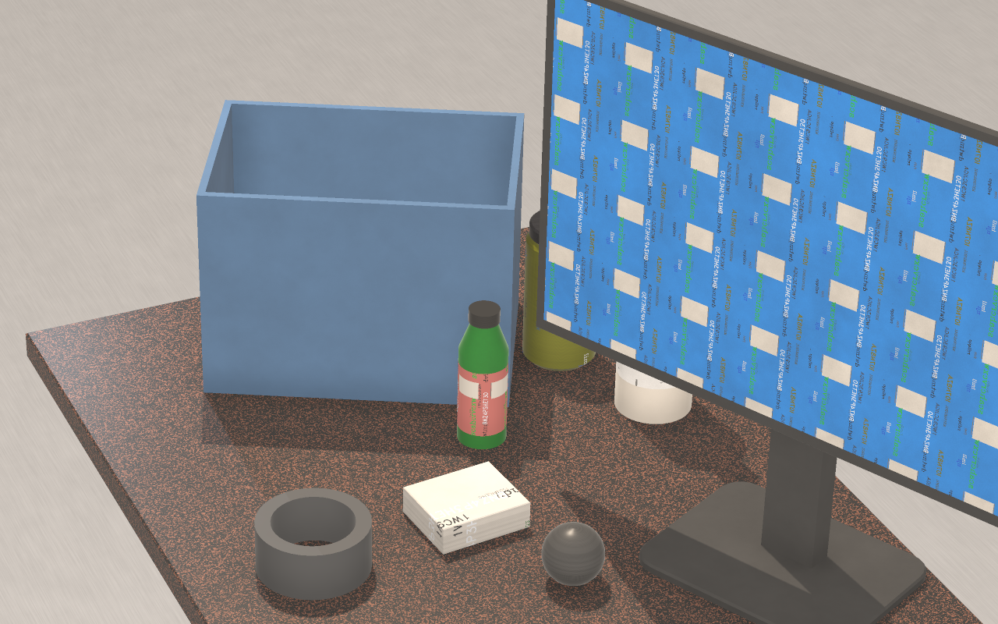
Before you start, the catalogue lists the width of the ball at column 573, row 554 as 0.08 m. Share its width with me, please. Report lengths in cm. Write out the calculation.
Actual size ≈ 8.0 cm (given)
There's nothing to calculate: the width is 8.0 cm.
